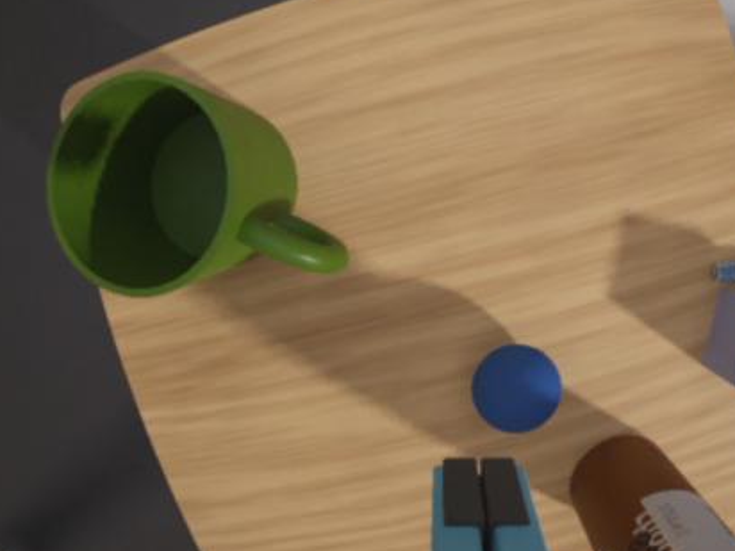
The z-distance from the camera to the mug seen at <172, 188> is 0.261 metres.
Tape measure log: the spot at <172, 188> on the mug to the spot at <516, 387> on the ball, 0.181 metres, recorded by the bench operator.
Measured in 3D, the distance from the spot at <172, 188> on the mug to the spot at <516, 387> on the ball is 0.181 metres.
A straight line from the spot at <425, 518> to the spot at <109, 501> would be 0.184 metres long.
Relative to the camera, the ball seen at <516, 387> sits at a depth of 0.221 metres.
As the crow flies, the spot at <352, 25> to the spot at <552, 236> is 0.134 metres.
